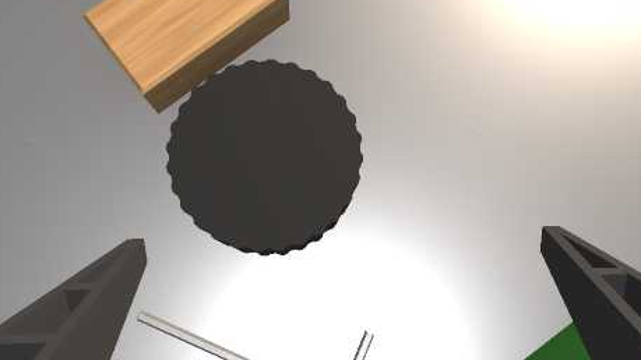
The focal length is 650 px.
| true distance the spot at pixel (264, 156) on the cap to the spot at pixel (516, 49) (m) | 0.11 |
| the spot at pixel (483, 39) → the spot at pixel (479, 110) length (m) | 0.03 |
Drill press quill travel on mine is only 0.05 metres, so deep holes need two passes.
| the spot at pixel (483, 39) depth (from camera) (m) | 0.24 |
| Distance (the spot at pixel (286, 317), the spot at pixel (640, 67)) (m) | 0.16 |
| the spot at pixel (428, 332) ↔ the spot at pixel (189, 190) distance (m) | 0.09 |
